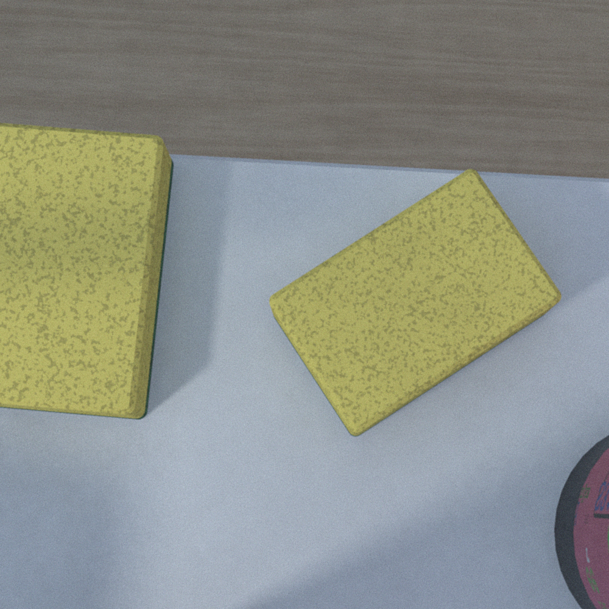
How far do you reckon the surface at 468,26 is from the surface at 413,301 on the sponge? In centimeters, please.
80 centimeters
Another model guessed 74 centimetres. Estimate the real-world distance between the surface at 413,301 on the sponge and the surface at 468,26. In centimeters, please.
80 centimeters
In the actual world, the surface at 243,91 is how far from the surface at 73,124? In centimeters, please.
16.4 centimeters
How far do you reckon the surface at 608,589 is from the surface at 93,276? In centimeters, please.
21.1 centimeters
